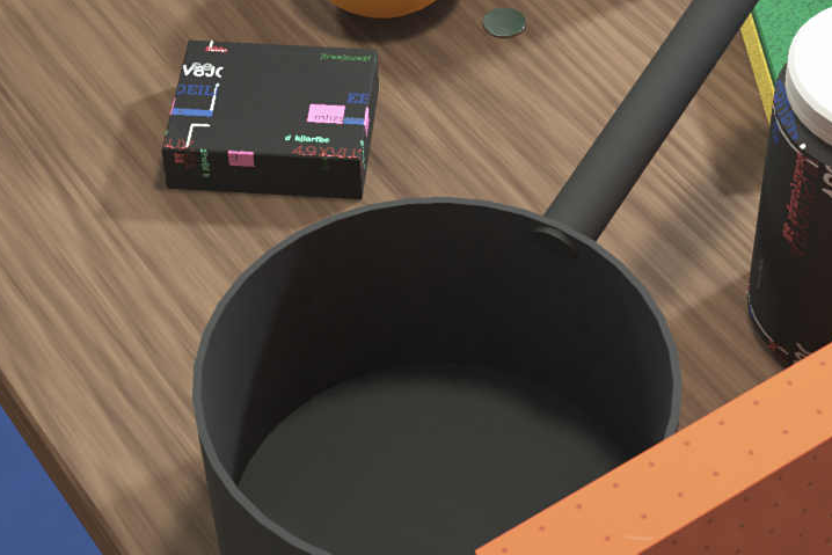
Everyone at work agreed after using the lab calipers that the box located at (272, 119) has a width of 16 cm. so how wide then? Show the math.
Physical size ≈ 16.0 cm (given)
So the width is 16.0 cm.
